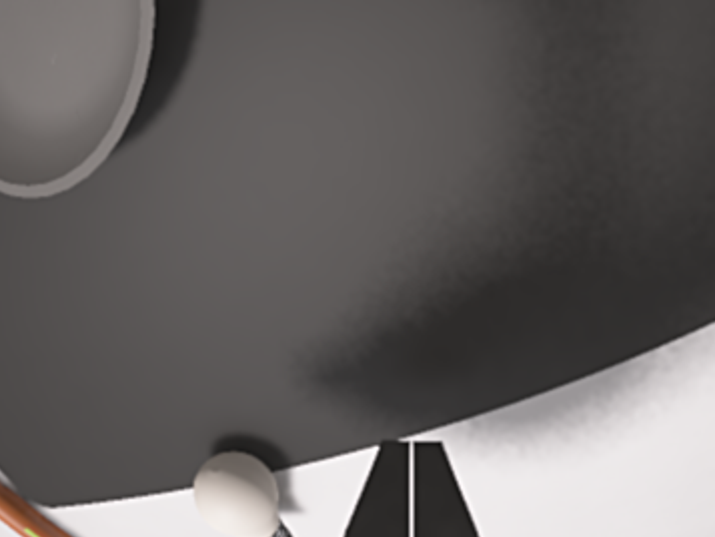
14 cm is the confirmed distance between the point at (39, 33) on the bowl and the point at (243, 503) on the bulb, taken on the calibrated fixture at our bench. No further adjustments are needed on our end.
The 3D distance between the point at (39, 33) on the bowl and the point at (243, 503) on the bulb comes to 14 cm.
